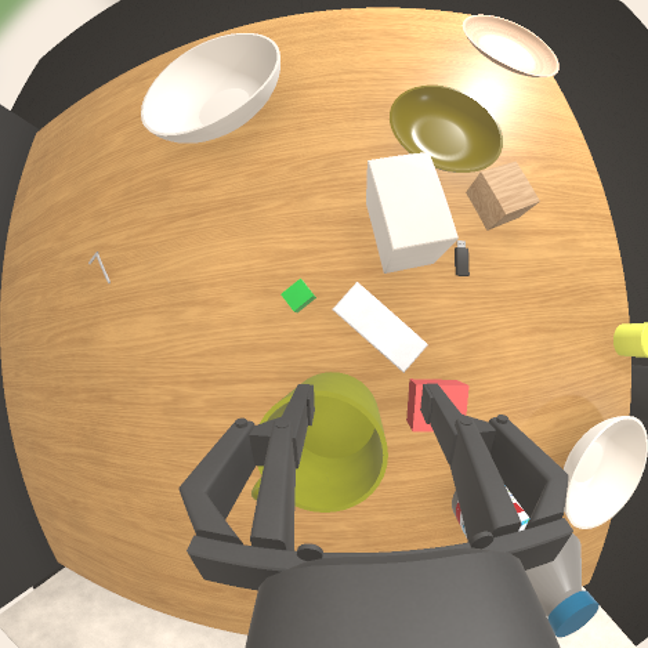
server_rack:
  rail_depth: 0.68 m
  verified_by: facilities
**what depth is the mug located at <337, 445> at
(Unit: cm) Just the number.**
25.4

